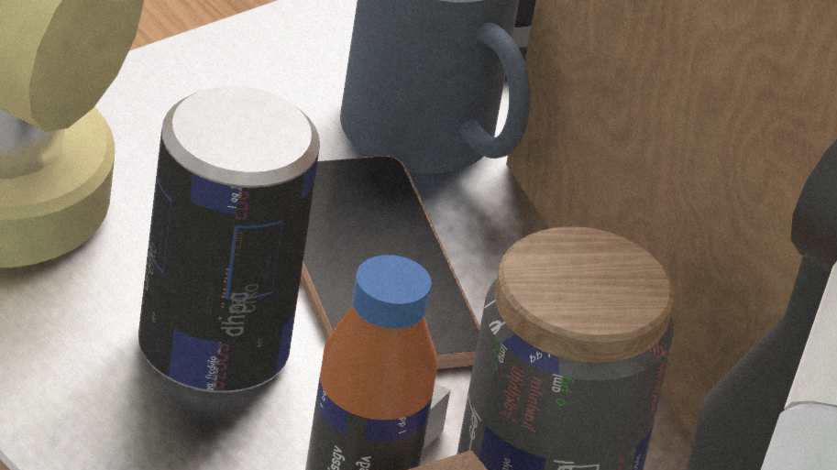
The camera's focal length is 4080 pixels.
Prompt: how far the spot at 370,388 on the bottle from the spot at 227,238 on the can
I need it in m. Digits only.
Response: 0.11

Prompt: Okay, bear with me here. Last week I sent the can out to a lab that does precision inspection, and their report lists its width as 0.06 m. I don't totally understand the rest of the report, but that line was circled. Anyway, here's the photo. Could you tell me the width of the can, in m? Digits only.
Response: 0.06

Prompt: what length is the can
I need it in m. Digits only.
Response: 0.12

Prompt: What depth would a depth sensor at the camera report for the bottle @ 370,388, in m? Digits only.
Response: 1.51

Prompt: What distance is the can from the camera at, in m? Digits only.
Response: 1.58

